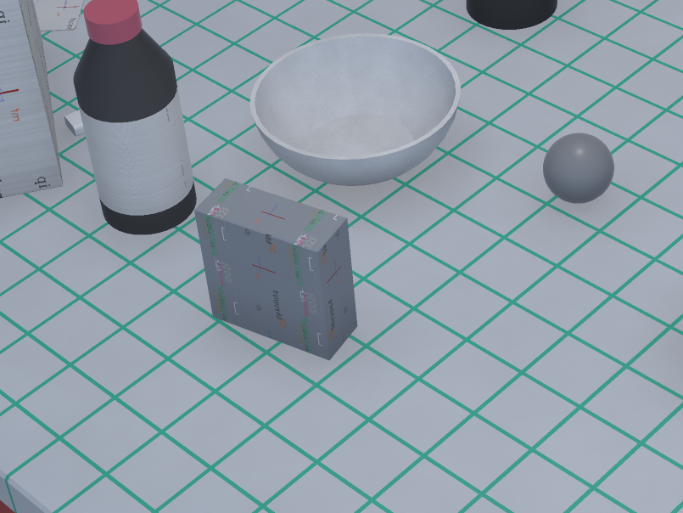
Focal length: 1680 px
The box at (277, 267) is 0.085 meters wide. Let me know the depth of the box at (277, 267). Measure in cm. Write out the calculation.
Physical size = 8.5 cm (given)
Edge pixels: (200, 243), (354, 294)
Size in pixels = √((354 - 200)² + (294 - 243)²) = 162 px
Depth = focal length × physical size / size in pixels = 1680 × 8.5 / 162 = 88.1 cm
